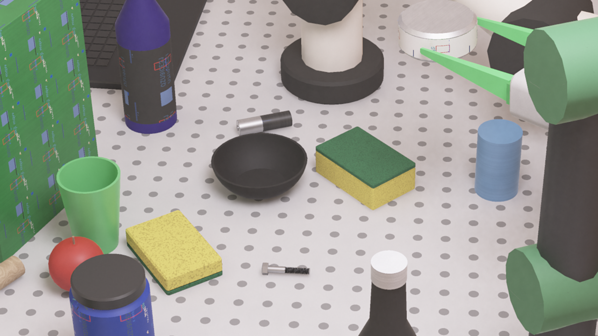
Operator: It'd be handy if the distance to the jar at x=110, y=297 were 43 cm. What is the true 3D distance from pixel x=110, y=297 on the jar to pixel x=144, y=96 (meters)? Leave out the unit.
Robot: 0.48
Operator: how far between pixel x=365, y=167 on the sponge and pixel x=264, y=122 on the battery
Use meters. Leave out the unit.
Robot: 0.18
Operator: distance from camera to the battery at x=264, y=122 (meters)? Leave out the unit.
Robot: 1.91
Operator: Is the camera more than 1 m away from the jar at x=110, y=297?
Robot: yes
